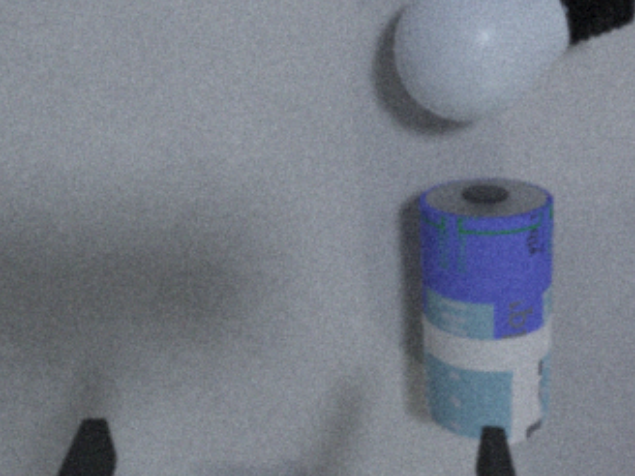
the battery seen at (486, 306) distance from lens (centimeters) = 17
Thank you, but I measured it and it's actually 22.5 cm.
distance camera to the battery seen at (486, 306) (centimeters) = 22.5
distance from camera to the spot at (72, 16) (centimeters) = 22.8
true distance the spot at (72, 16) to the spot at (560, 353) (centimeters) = 21.5
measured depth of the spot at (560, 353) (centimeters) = 28.3
